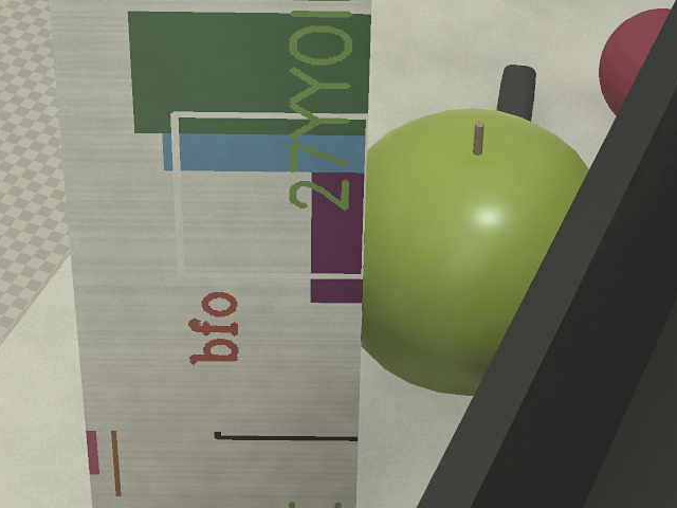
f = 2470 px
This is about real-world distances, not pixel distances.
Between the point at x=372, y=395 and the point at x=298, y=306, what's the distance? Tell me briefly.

Close to 139 mm.

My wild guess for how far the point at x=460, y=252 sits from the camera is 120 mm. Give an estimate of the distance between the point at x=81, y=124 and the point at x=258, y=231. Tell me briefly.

About 49 mm.

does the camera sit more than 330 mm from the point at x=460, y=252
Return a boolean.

true

